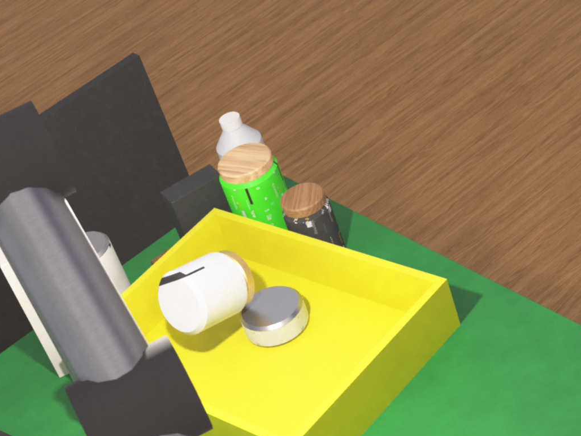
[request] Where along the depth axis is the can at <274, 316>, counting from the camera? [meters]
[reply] 1.84 m
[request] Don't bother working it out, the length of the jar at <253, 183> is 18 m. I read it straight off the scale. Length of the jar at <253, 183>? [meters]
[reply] I think there's been a mix-up: it looks like 0.11 m, not 18 m.
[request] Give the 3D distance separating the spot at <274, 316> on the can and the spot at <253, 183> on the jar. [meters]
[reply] 0.21 m
